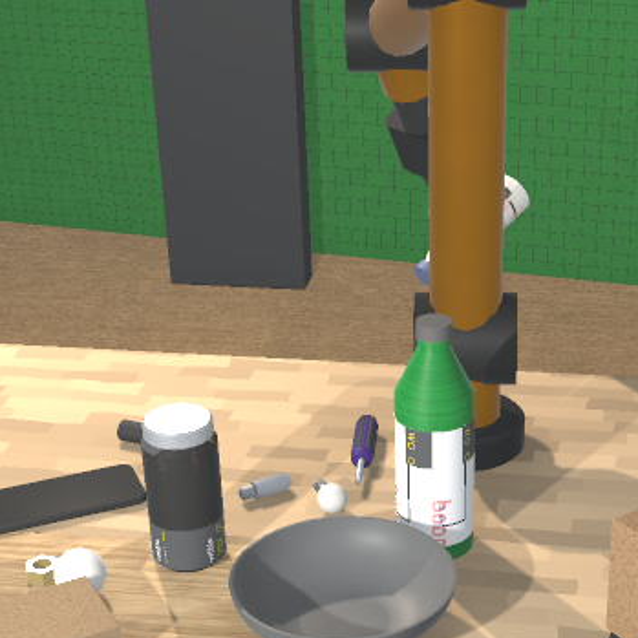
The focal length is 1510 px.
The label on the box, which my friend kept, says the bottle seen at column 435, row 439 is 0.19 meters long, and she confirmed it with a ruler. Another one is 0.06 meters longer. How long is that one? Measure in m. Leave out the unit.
0.25

